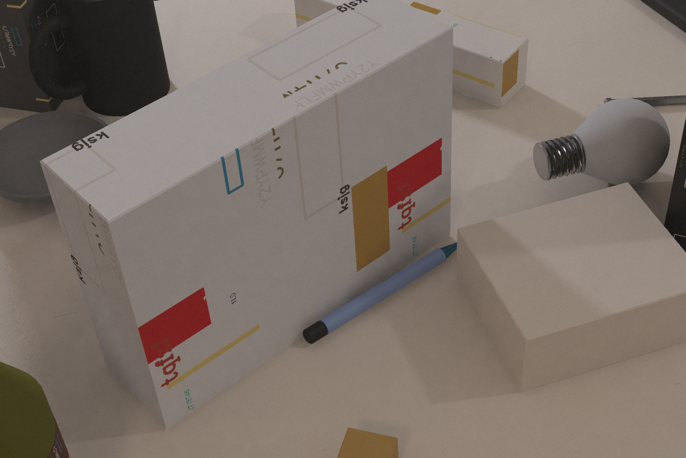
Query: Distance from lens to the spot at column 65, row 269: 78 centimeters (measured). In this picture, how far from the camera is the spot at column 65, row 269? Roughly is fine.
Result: The distance between the lens and the spot at column 65, row 269 is 78 centimeters.
